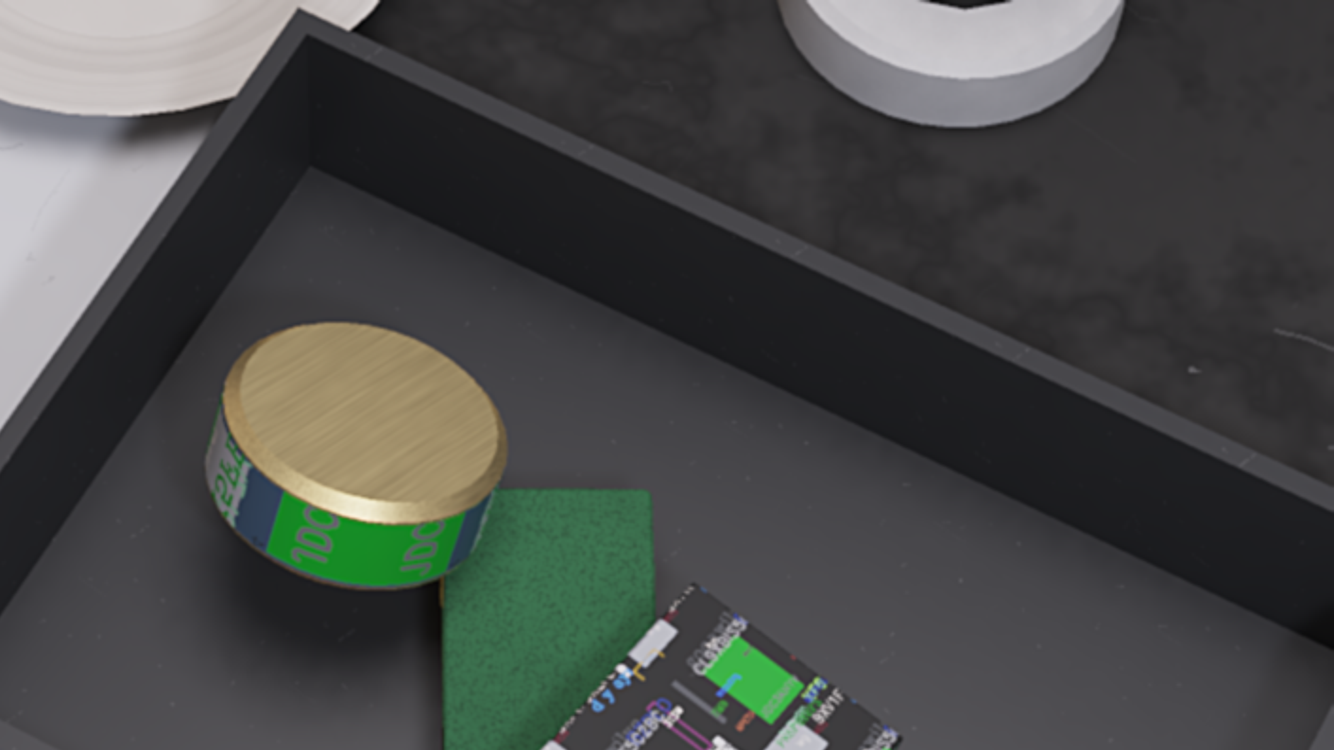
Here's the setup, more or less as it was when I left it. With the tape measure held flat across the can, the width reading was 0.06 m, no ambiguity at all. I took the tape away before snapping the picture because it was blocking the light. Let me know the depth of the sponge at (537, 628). 0.91 m
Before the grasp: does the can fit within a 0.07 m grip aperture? yes
